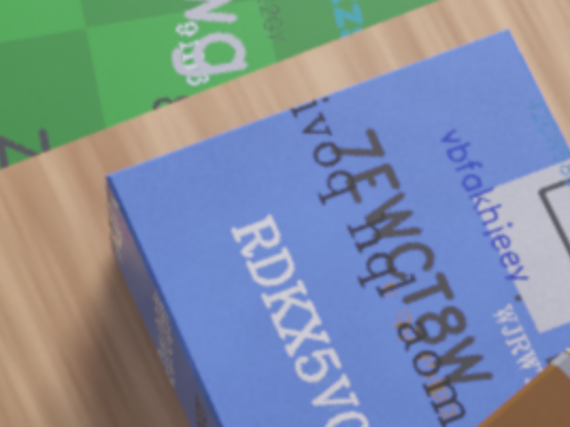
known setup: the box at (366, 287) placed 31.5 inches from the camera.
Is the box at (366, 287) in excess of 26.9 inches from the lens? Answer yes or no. Yes.
